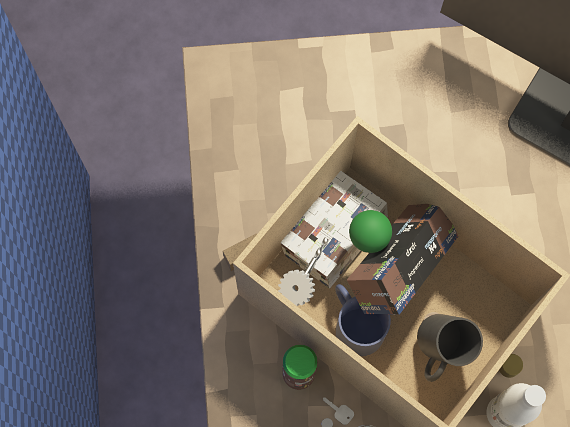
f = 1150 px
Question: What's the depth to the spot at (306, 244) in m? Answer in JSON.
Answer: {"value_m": 1.87}

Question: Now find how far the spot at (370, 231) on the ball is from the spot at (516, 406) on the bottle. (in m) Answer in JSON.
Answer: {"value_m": 0.34}

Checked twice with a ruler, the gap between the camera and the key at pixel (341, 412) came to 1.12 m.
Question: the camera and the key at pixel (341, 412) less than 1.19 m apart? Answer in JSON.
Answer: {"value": true}

